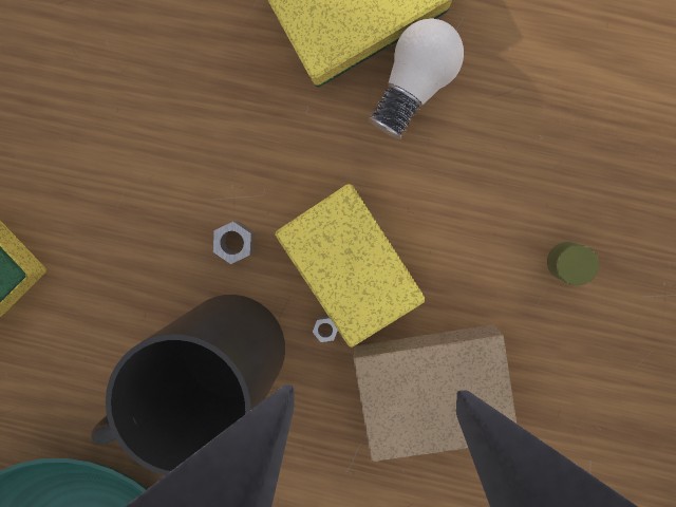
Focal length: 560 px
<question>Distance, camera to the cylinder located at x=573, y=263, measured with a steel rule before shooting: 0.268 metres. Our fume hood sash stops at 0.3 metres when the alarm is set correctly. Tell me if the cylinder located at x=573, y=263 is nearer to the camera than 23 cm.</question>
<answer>no</answer>
